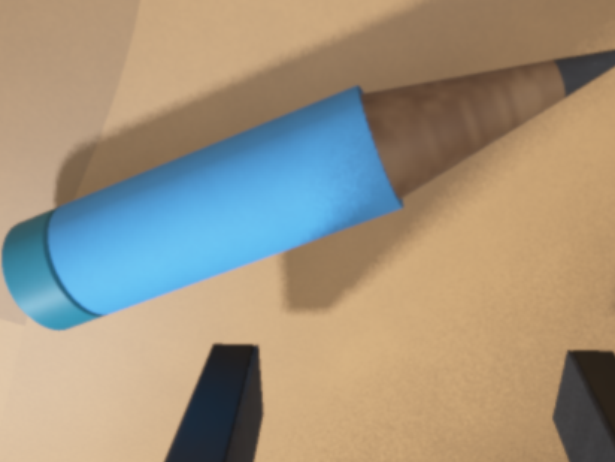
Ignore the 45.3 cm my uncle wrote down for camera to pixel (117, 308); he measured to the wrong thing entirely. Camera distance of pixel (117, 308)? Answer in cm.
9.8
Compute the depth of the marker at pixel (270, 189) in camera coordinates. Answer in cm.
8.4
